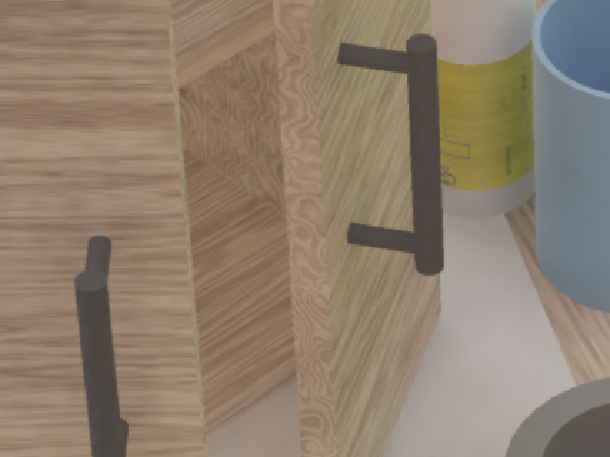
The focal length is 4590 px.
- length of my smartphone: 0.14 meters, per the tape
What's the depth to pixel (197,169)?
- About 1.9 meters.
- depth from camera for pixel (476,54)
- The depth is 1.8 meters.
